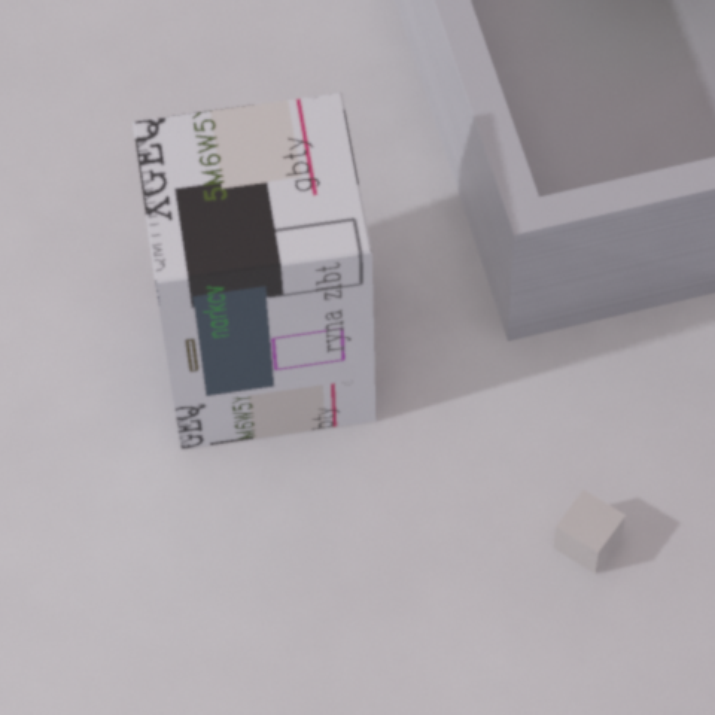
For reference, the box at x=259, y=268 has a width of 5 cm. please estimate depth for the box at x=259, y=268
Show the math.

Physical size = 5.0 cm (your figure)
Opposite edges: (155, 285), (370, 254)
Apparent size = √((370 - 155)² + (285 - 254)²) = 217 px
Focal length ≈ 2740 px
Distance = focal length × physical size / apparent size = 2740 × 5.0 / 217 = 63.1 cm
